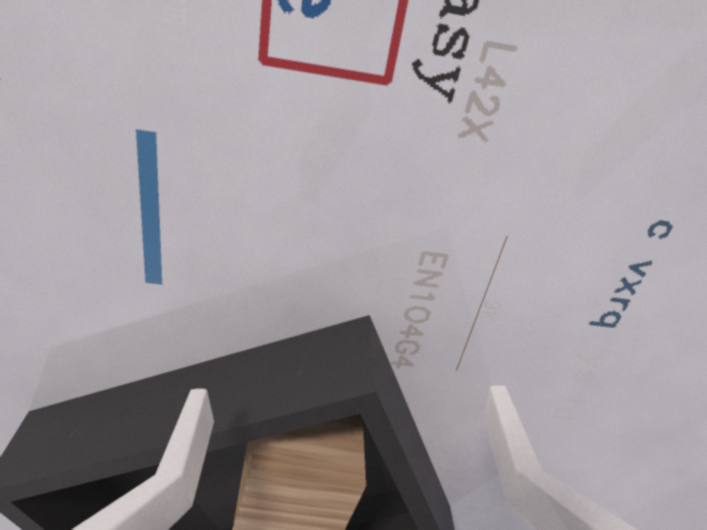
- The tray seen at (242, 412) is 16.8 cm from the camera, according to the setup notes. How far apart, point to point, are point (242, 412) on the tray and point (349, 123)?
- 9.6 cm
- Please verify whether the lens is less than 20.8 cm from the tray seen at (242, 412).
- yes
